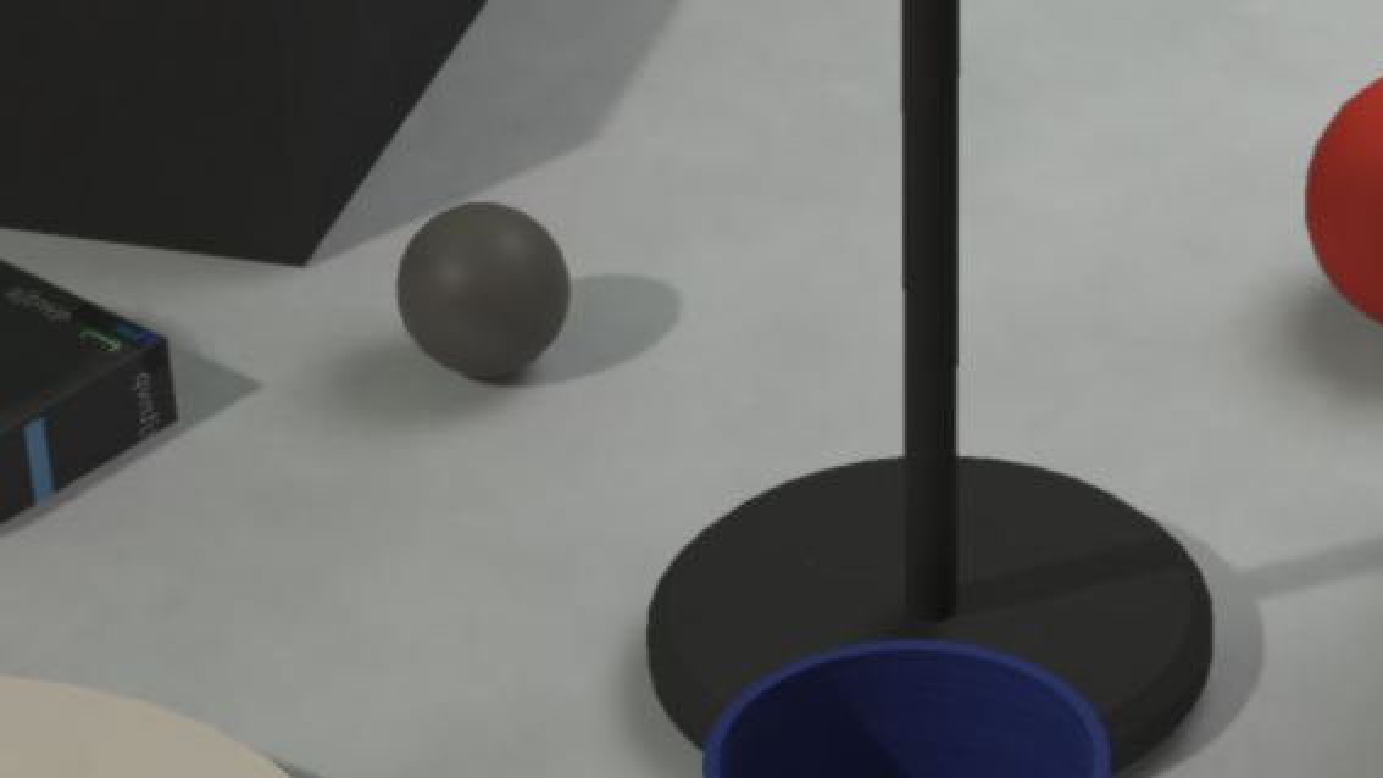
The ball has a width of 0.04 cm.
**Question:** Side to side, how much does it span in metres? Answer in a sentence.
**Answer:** About 0.04m, going by the photo. Is 0.04 cm a typo?

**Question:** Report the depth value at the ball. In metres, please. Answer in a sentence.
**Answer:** It's about 1.34m away.

